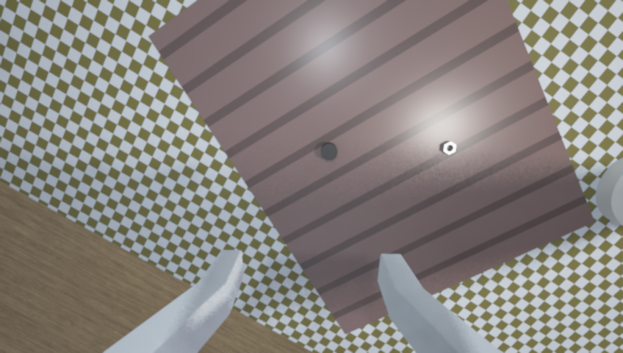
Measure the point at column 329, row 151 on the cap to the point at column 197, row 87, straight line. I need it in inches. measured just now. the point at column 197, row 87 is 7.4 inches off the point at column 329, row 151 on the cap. 7.4 inches
